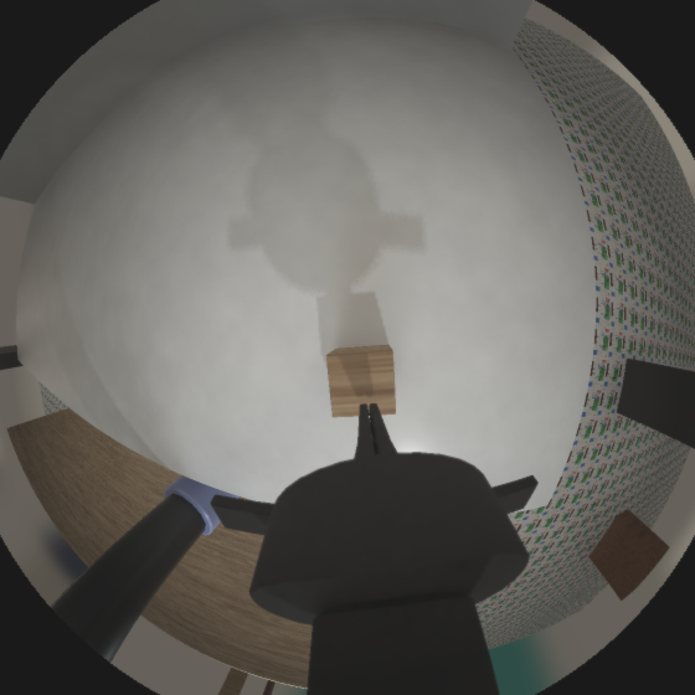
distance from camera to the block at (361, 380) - 16.5 centimetres.
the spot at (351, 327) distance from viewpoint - 20.7 centimetres.
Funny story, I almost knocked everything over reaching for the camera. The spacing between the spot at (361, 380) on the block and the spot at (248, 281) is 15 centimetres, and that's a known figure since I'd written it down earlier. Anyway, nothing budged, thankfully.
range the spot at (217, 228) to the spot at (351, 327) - 18.6 centimetres.
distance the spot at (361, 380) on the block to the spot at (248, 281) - 15 centimetres.
